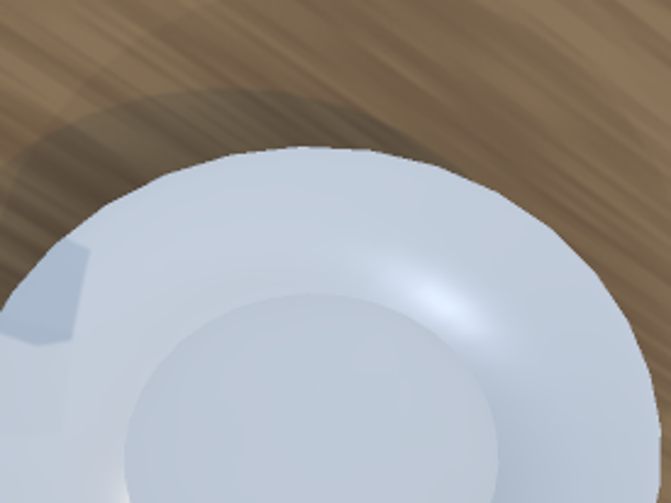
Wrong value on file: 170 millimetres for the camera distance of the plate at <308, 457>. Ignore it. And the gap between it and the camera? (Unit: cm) ~22.7 cm
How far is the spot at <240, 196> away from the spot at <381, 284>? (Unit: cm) ~3.5 cm
